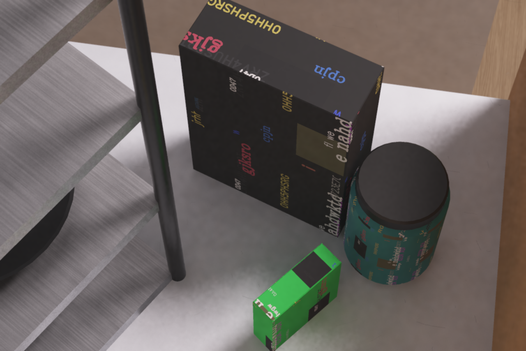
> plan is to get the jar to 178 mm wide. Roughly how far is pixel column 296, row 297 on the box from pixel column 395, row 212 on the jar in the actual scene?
about 110 mm
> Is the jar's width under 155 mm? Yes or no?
yes
